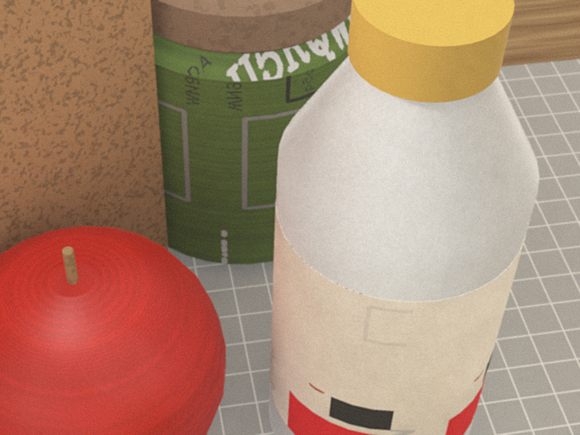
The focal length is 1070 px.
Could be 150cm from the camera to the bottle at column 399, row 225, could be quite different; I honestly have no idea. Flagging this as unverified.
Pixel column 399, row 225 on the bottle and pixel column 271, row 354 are 7.9cm apart.
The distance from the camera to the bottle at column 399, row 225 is 21cm.
